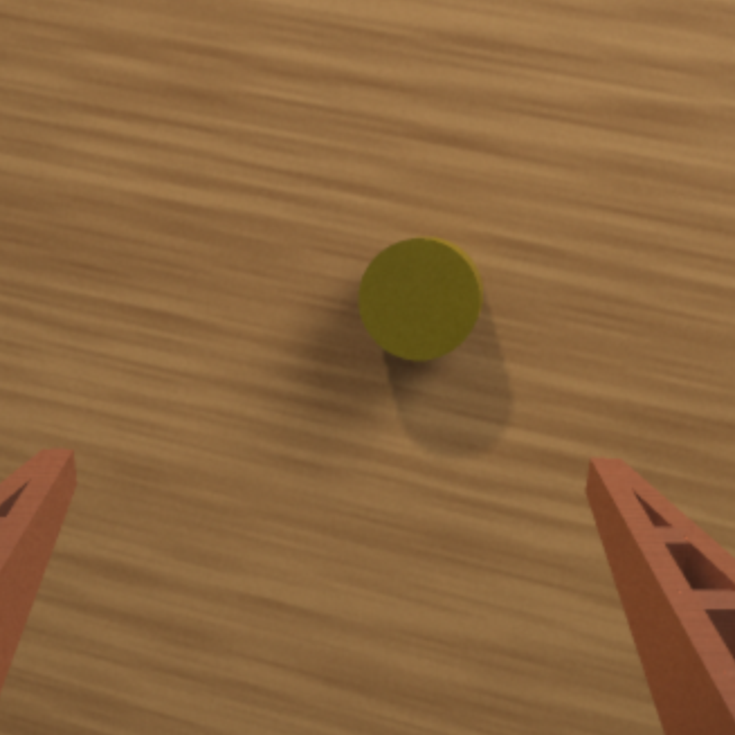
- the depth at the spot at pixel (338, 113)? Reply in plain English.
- 37.8 cm from the camera.
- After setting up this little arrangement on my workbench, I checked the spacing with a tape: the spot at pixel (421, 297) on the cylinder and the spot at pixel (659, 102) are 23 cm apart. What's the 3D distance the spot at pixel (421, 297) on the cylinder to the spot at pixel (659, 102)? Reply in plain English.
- You said it's 23 cm.
